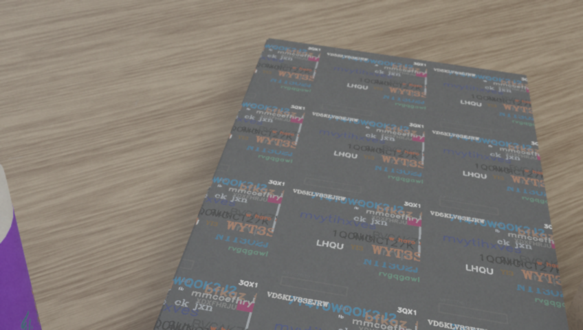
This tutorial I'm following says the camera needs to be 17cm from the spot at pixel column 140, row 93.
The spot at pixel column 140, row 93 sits 38cm from the camera.
